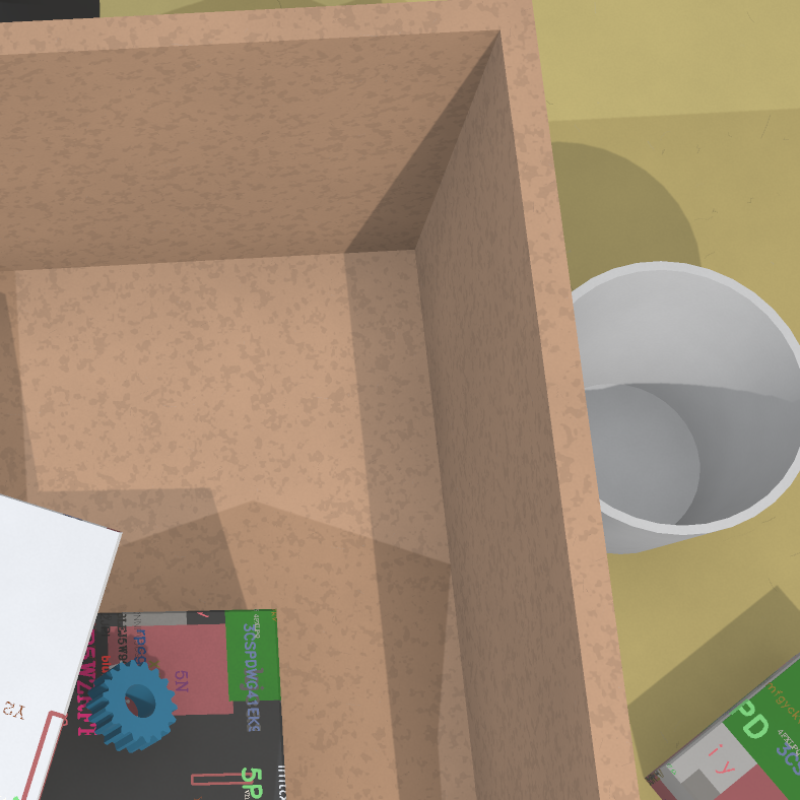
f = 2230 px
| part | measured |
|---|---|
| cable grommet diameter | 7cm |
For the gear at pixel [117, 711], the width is 3cm.
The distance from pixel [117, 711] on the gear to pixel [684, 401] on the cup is 24cm.
